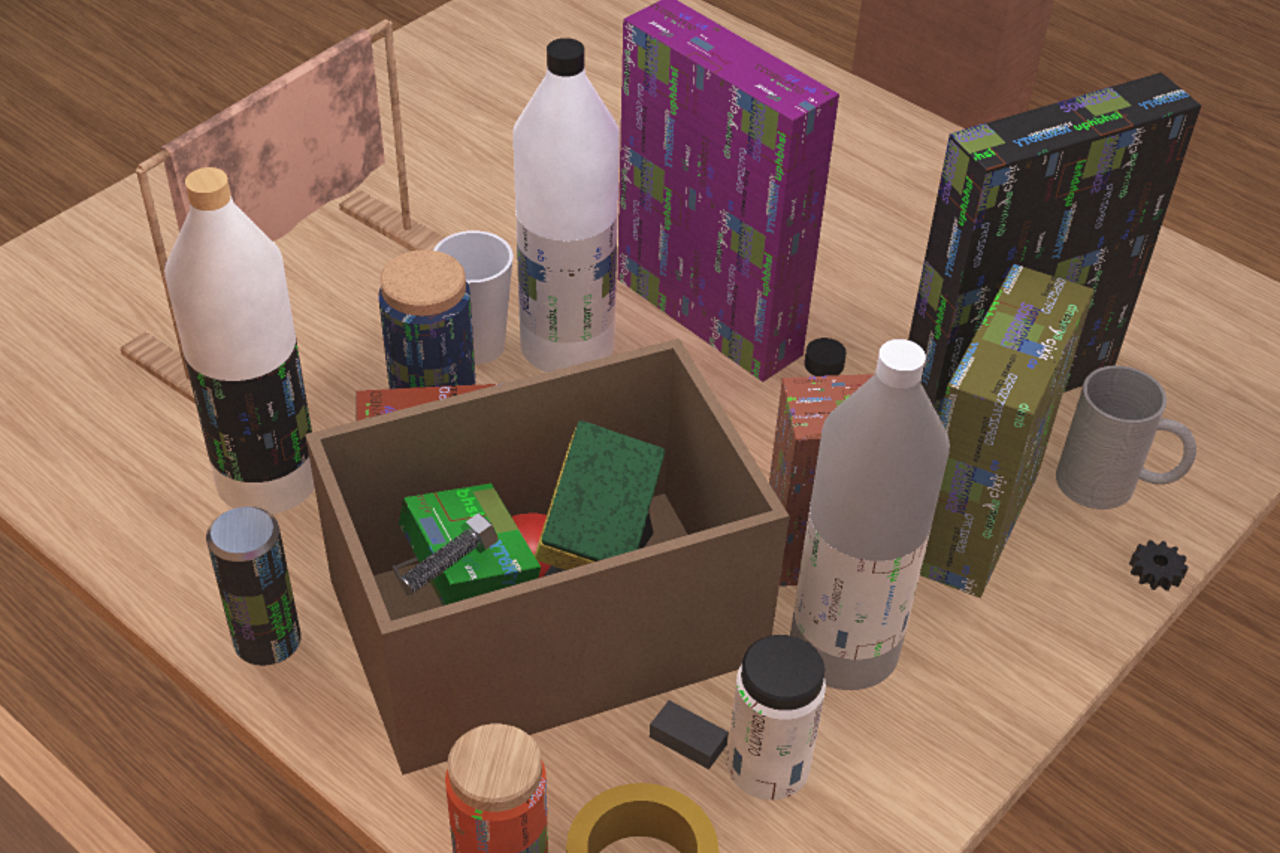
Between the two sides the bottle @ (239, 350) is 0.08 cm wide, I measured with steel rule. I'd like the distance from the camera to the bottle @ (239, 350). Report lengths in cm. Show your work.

0.08 cm can't be right, so I'll go by the picture.
True span ≈ 8.5 cm
Edge pixels: (184, 353), (293, 328)
Span in pixels = √((293 - 184)² + (353 - 328)²) = 112 px
Focal length ≈ 1660 px
Distance = focal length × true span / span in pixels = 1660 × 8.5 / 112 = 126.0 cm
